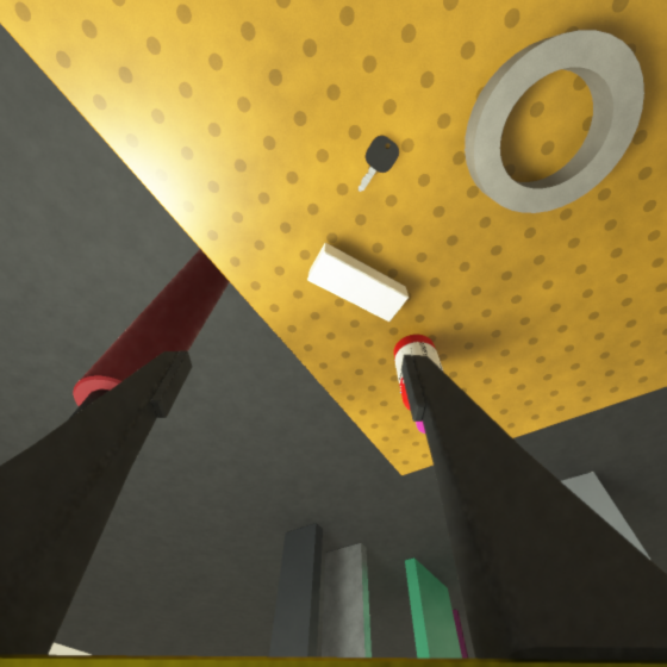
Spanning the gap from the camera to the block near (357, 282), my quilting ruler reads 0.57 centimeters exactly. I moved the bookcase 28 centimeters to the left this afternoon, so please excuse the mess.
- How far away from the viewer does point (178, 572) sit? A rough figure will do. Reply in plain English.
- 233 centimeters from the camera.
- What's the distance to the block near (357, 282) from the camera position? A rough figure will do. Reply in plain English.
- It looks closer to 32 centimeters, so I'd double-check that 0.57 centimeters.
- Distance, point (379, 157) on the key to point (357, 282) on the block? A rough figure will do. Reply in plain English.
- Straight line: 10 centimeters.
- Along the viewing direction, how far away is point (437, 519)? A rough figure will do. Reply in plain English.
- Close to 187 centimeters.
